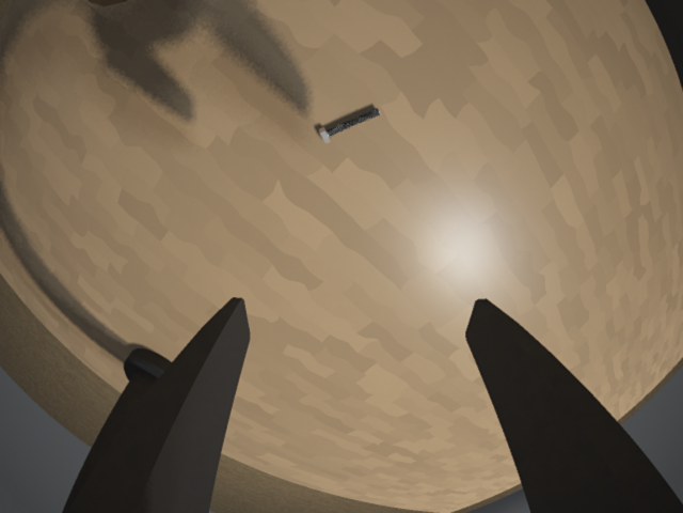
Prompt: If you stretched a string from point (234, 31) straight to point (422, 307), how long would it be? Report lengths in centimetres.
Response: About 26.2 cm

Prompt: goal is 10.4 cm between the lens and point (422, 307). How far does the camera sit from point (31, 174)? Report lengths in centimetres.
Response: About 18.1 cm

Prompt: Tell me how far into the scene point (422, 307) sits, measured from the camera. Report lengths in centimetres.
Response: About 24.5 cm

